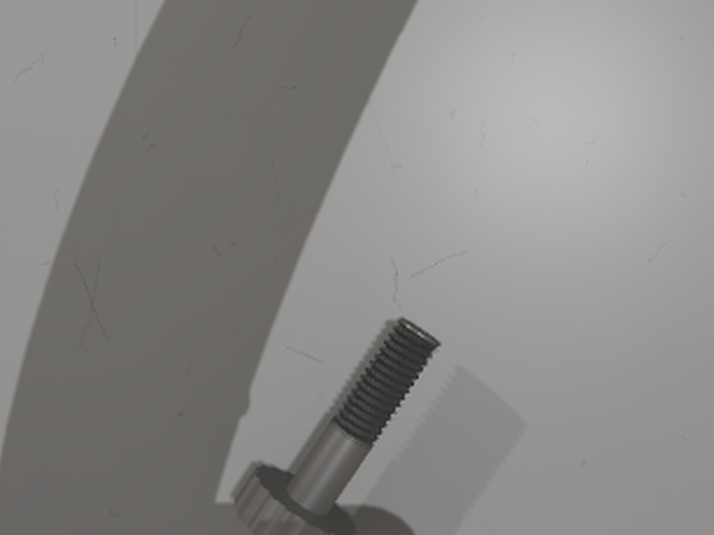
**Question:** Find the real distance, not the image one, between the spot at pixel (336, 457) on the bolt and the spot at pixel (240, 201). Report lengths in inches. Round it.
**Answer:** 3 inches

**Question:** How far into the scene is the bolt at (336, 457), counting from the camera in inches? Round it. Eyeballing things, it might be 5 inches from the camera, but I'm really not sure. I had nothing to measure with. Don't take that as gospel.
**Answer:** 8 inches

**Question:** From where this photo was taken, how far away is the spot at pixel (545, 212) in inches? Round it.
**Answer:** 9 inches

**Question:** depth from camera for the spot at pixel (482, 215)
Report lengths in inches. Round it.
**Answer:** 9 inches

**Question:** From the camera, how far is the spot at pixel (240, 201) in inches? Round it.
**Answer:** 9 inches

